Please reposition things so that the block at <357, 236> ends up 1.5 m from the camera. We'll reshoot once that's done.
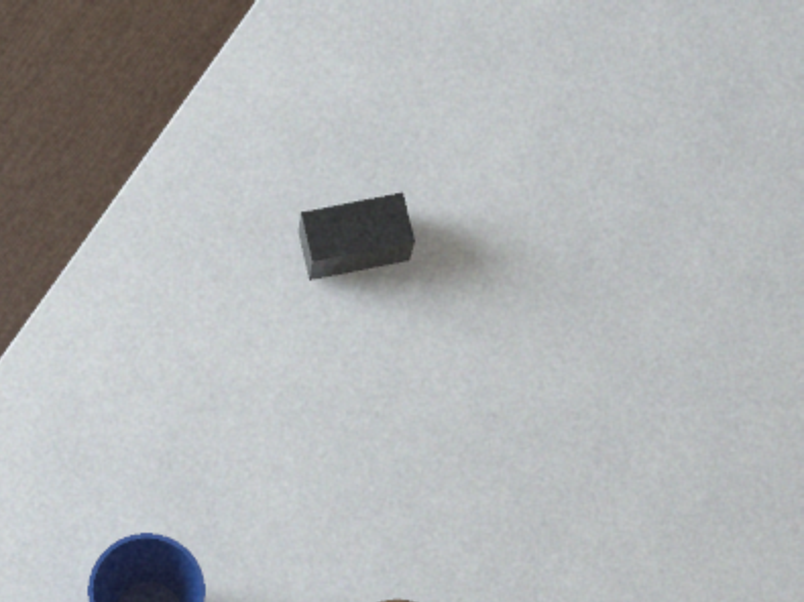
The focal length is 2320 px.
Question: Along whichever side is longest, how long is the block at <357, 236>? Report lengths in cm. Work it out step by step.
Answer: Distance from the camera ≈ 141.6 cm
Edge pixels: (301, 247), (409, 225)
Size in pixels = √((409 - 301)² + (247 - 225)²) = 110 px
Actual size = distance from the camera × size in pixels / focal length = 141.6 × 110 / 2320 = 6.7 cm
